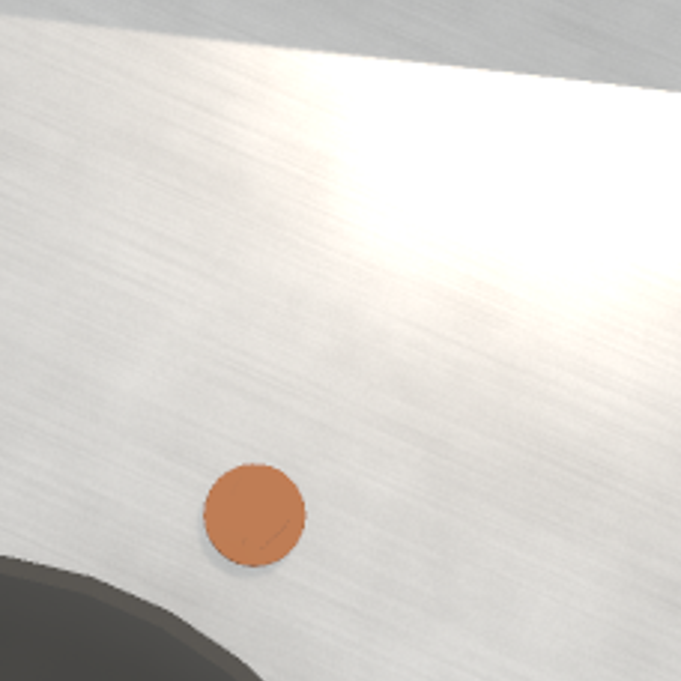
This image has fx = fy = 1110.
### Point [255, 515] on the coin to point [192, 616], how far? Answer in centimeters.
2.5 cm

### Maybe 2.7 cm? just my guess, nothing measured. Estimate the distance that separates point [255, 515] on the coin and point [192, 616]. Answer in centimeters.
2.5 cm

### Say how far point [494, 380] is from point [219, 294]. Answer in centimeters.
6.5 cm

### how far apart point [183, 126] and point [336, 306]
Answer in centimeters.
5.6 cm

